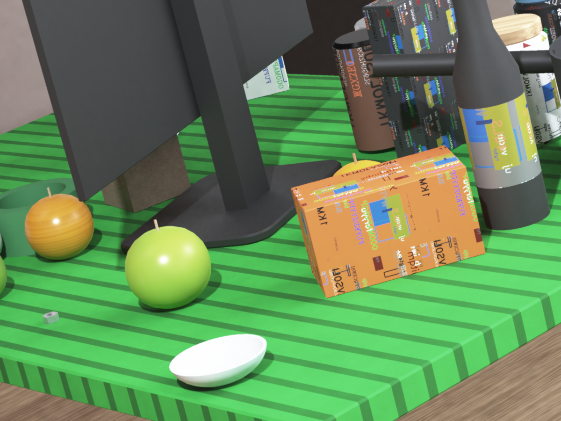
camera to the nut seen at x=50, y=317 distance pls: 1.99 meters
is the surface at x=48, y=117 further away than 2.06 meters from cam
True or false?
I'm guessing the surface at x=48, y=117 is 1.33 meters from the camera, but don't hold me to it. True
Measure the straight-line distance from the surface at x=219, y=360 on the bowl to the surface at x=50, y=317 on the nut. 0.27 meters
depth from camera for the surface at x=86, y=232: 2.16 meters
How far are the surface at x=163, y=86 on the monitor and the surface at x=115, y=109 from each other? 0.1 meters
